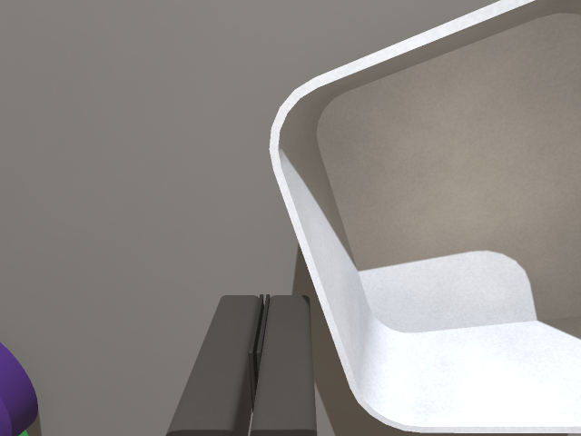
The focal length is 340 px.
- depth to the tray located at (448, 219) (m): 0.109
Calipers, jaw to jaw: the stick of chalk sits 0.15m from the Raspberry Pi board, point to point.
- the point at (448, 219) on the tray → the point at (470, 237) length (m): 0.009
